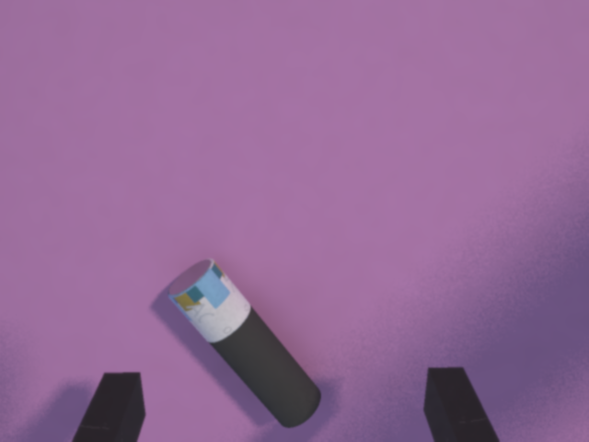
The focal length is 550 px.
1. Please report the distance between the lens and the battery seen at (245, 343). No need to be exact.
about 14 cm
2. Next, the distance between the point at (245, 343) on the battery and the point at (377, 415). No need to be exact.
about 5 cm
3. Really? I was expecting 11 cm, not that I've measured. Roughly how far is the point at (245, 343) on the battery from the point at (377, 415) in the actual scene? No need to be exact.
about 5 cm
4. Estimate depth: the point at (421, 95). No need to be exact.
about 13 cm
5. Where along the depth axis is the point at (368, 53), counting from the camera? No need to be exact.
about 12 cm
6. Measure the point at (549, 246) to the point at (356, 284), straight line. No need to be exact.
about 5 cm
